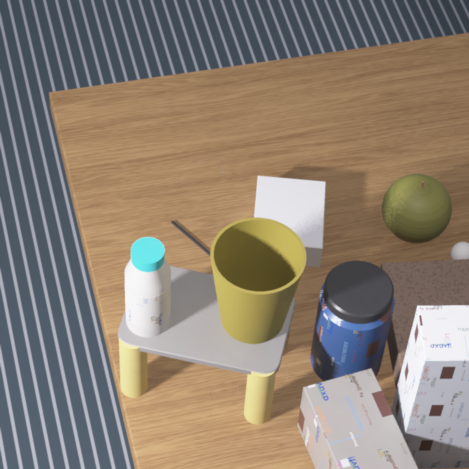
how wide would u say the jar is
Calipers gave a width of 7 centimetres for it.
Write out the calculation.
True size ≈ 7.0 cm, as given
There's nothing to calculate: the width is 7.0 cm.
